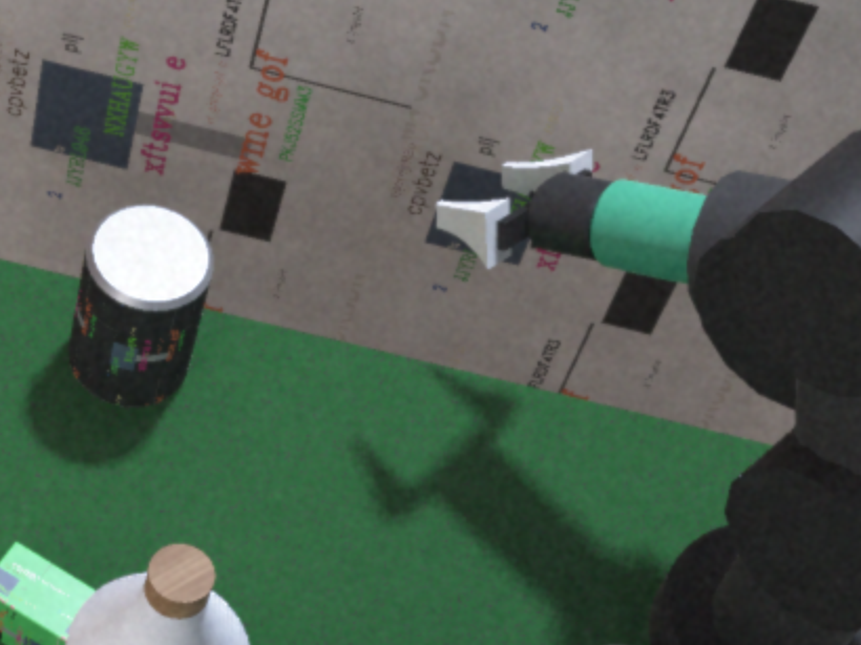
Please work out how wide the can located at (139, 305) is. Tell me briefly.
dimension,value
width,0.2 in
I think there's been a mix-up: it looks like 0.2 feet, not 0.2 in.
